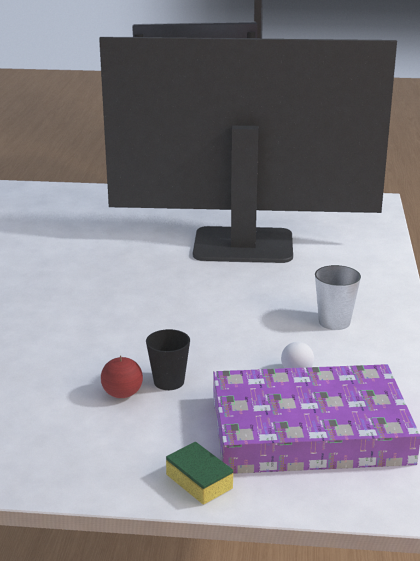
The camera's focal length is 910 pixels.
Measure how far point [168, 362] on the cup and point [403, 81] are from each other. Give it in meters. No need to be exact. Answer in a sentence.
From point [168, 362] on the cup to point [403, 81] it is 4.5 metres.

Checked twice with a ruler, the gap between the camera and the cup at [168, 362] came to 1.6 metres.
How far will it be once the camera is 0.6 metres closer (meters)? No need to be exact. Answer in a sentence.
Going by the figure you gave, it's 1 metre.

